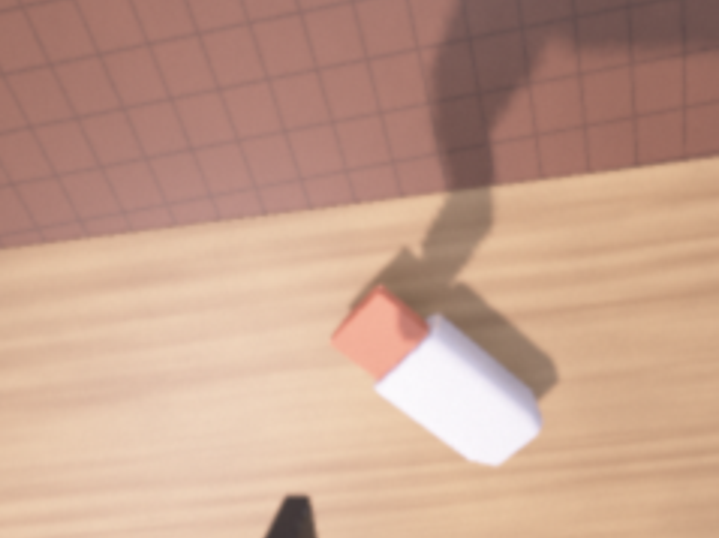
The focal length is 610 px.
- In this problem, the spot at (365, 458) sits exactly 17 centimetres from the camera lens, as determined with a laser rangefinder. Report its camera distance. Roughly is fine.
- 17 centimetres
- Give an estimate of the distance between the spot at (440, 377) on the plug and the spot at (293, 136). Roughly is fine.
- ~6 centimetres
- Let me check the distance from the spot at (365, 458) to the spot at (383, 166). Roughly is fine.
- ~8 centimetres
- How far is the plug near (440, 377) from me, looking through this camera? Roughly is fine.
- ~14 centimetres
